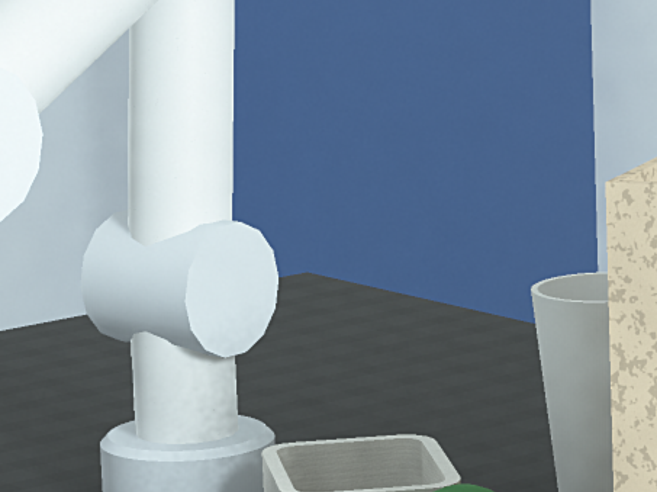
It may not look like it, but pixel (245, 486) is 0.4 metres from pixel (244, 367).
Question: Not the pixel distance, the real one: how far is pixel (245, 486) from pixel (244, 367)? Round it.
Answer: I'll go with the given 0.4 metres.

